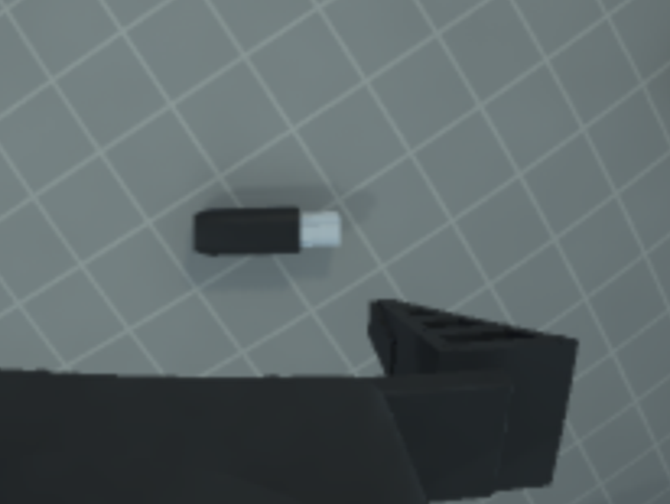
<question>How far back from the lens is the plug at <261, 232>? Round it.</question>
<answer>Somewhere near 0.28 m.</answer>
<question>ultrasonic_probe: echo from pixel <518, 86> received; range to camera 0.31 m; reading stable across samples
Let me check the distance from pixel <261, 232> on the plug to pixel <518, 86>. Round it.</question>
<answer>I get 0.13 m.</answer>
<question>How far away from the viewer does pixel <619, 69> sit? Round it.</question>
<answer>0.31 m.</answer>
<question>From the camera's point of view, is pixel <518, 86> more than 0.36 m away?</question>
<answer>no</answer>
